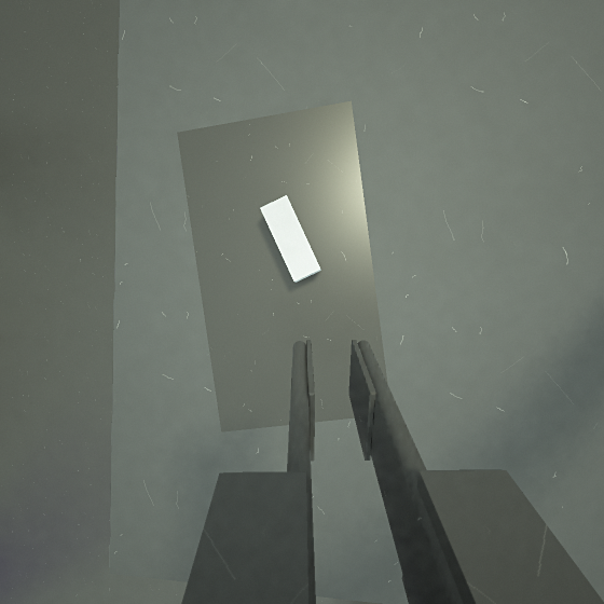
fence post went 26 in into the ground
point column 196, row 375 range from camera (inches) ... 14.7
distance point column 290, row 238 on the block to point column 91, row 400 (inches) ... 47.8
